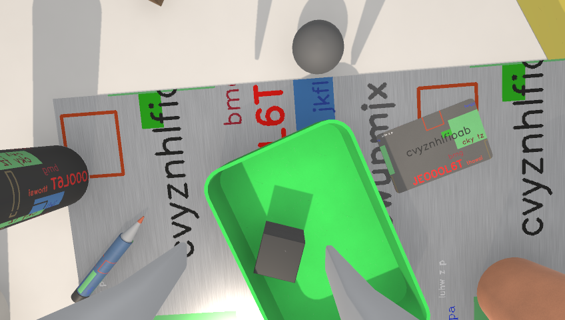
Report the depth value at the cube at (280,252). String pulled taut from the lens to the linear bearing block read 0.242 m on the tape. 0.257 m
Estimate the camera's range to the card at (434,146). 0.281 m
